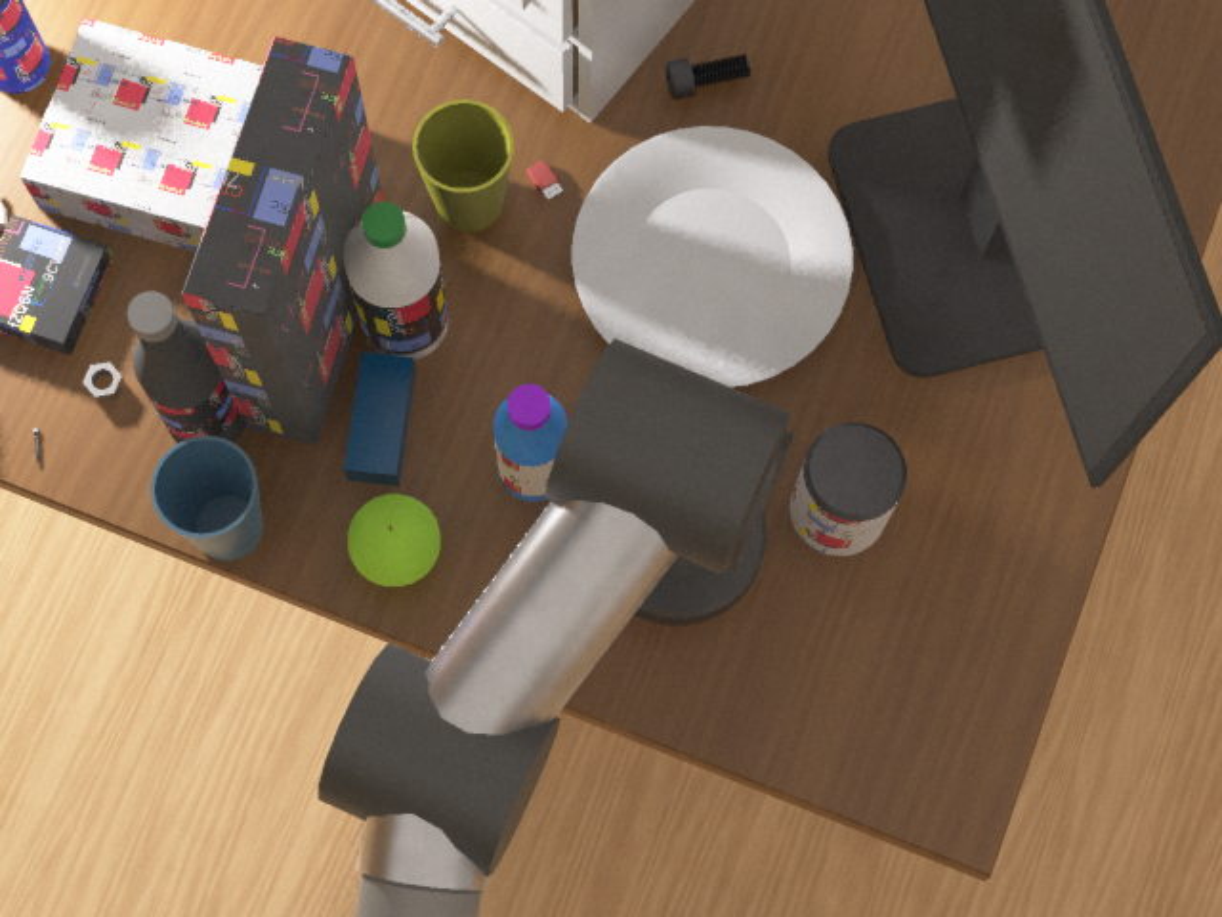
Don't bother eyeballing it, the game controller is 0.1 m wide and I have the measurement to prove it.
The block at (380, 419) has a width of 0.04 m.
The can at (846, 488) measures 0.07 m across.
